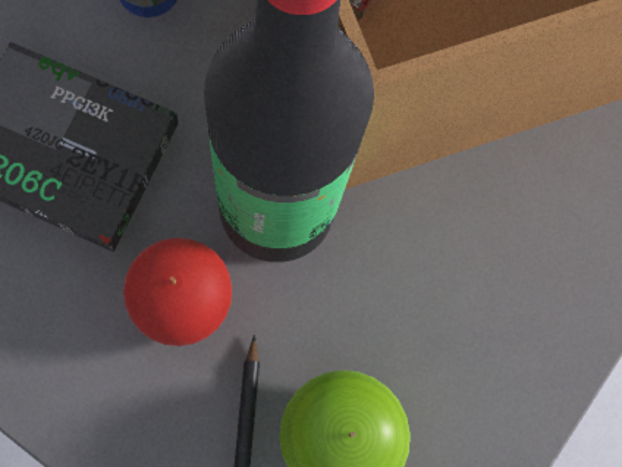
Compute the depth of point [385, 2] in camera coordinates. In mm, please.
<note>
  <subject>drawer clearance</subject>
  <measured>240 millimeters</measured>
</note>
Around 606 millimeters.
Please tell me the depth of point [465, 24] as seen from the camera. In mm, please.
Around 606 millimeters.
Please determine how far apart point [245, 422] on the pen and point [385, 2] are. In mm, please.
Around 300 millimeters.
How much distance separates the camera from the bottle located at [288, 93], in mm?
Around 342 millimeters.
